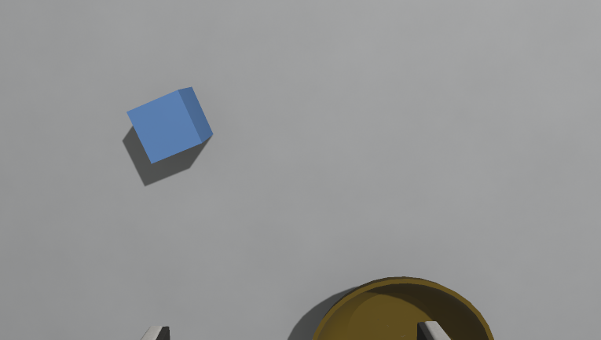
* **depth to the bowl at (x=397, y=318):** 33 cm
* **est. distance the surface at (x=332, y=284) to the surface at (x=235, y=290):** 7 cm
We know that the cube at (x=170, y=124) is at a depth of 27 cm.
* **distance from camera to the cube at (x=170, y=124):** 27 cm
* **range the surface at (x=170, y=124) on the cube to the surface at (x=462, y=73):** 18 cm
